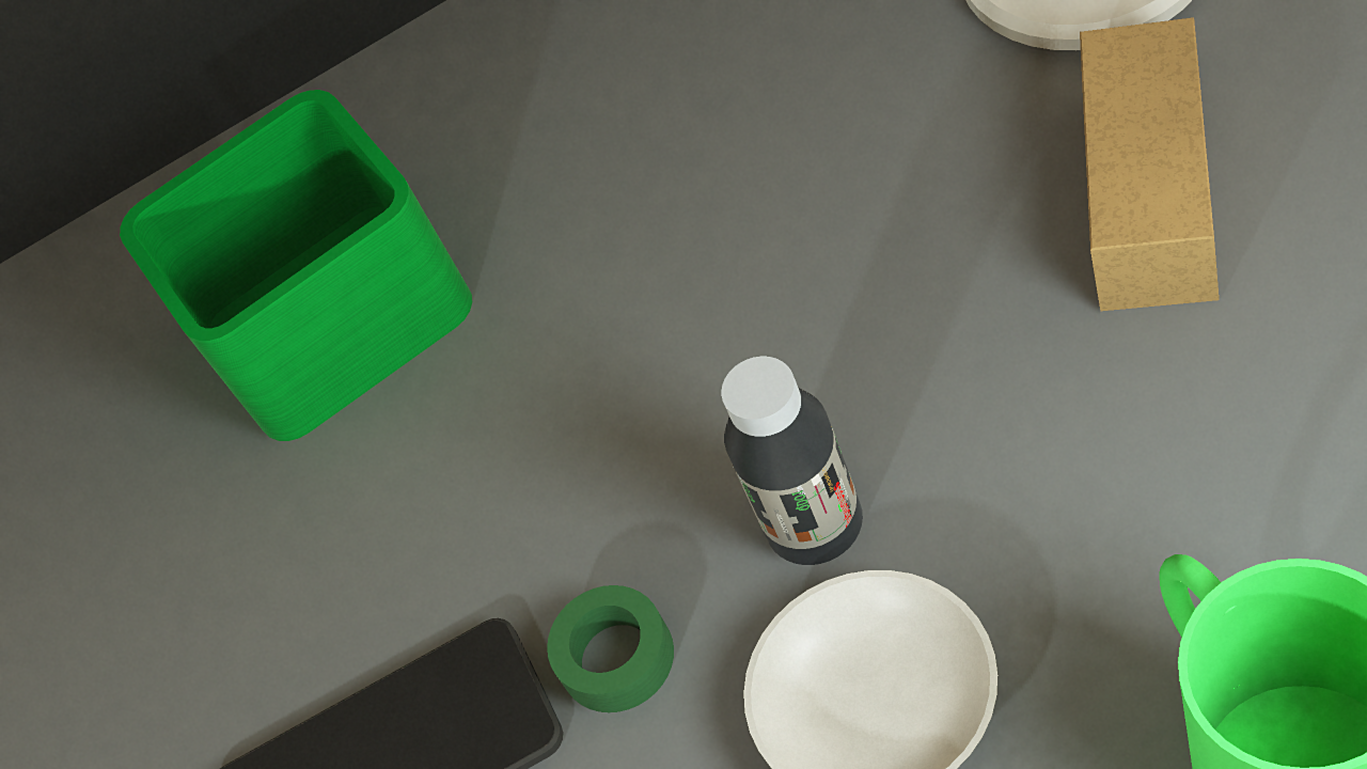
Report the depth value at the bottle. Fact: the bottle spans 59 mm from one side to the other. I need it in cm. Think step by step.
Actual size = 5.9 cm (given)
Edge pixels: (739, 479), (836, 440)
Size in pixels = √((836 − 739)² + (479 − 440)²) = 105 px
Focal length ≈ 2070 px
Distance = focal length × actual size ÷ size in pixels = 2070 × 5.9 ÷ 105 = 116.3 cm
